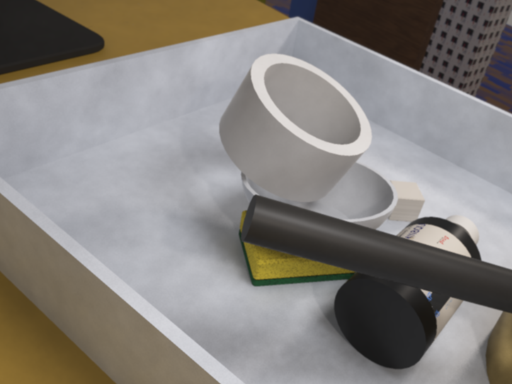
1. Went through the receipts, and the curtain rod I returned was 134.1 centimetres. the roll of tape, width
8.8 centimetres
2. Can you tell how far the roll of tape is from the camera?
Its depth is about 31.8 centimetres.
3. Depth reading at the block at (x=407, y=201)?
Approximately 43.7 centimetres.
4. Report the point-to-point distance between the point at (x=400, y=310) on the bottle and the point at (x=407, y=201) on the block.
About 15.7 centimetres, straight-line.
